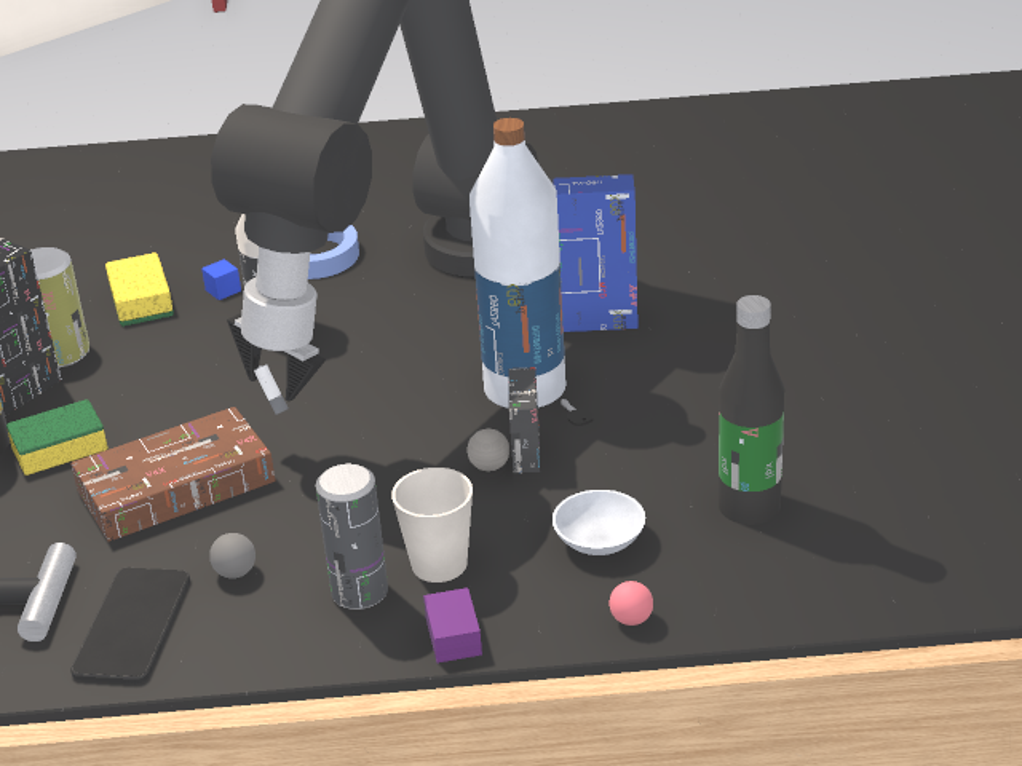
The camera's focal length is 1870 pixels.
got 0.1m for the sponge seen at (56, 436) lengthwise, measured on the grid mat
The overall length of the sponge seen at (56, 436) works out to 0.1m.
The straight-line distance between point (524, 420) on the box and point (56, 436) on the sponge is 0.5m.
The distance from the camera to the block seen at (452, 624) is 1.8m.
